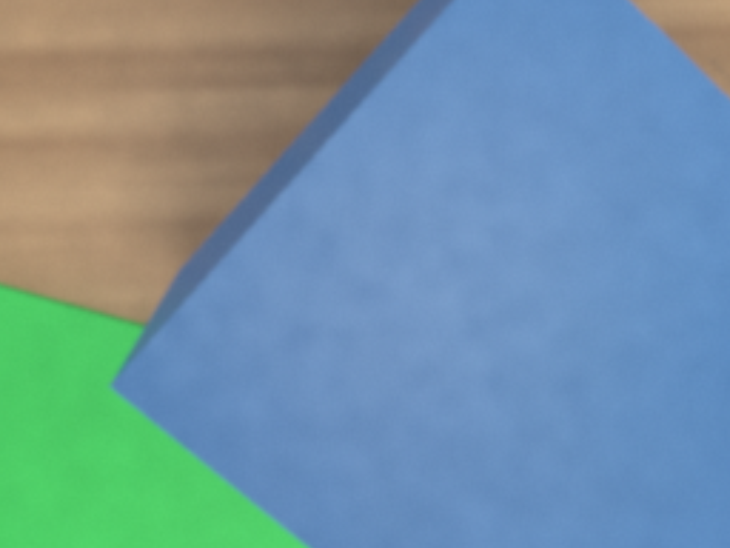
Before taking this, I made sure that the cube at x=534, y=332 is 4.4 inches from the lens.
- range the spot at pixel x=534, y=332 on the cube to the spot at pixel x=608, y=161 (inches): 0.6
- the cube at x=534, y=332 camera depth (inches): 4.4
